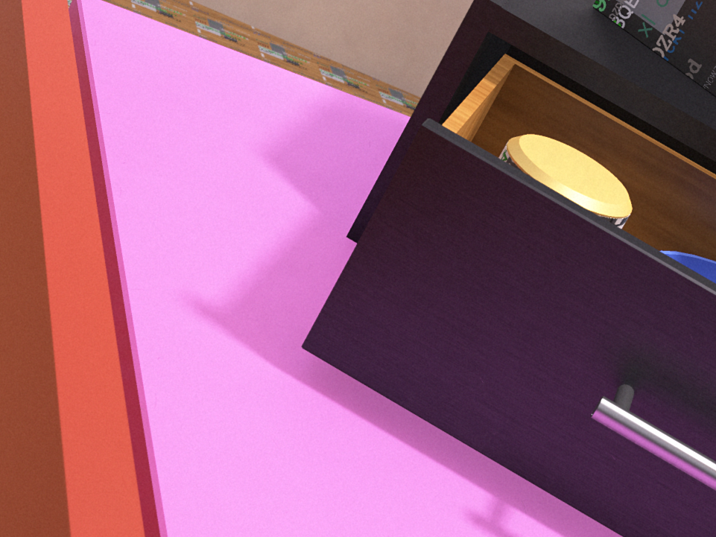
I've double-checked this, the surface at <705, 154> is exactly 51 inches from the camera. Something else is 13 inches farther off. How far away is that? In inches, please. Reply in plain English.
That would be 64 inches.
